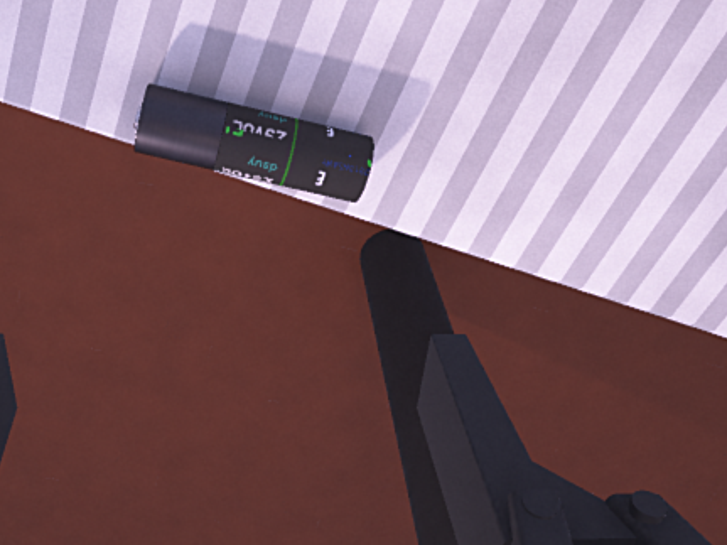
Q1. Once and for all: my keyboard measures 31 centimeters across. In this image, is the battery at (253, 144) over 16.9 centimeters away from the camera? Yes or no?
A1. yes

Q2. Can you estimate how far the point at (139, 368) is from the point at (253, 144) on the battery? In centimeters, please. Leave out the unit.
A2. 101.4

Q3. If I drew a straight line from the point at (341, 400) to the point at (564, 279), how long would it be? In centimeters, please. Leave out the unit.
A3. 98.4

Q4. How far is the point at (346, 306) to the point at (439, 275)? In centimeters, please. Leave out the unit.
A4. 13.8

